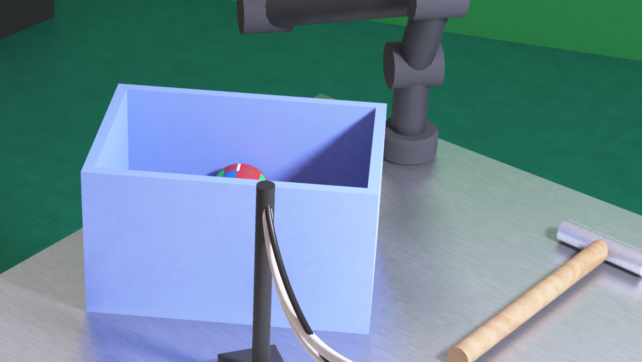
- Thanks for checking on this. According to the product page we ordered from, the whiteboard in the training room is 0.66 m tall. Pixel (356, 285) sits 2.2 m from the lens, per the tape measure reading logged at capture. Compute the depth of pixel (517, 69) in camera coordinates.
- 5.85 m
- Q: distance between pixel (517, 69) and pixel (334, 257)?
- 3.77 m
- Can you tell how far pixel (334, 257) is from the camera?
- 2.18 m
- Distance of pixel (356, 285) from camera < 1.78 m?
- No
